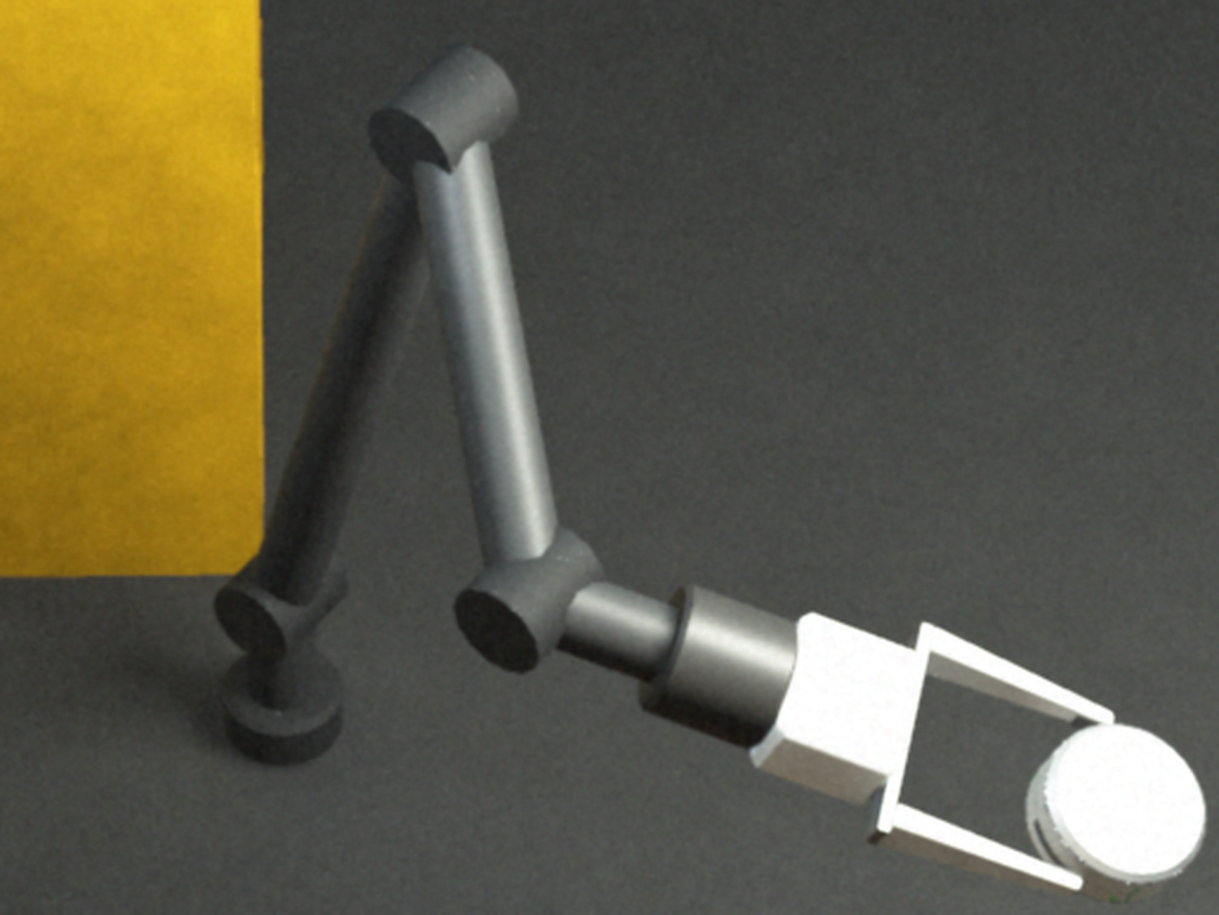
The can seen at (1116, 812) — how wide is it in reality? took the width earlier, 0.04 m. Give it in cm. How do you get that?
True size = 4.0 cm (as stated)
No estimate is needed, so the answer is 4.0 cm.
